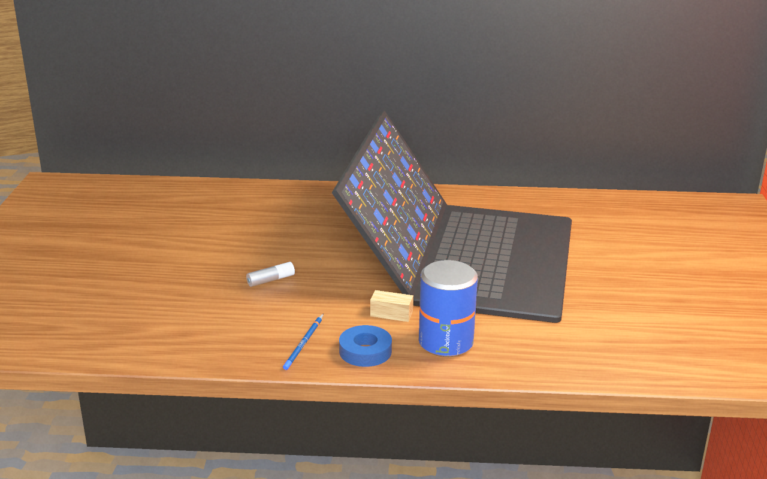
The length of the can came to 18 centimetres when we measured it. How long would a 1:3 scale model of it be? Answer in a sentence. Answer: Going by the figure you gave, it's 6 centimetres.
